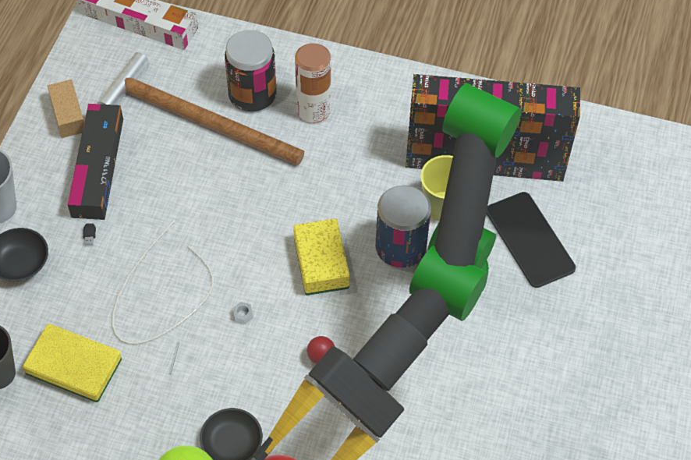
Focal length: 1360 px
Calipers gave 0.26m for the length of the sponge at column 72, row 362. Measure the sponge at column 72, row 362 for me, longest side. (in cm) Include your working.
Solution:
Physical size = 26.0 cm (given)
No estimate is needed, so the answer is 26.0 cm.
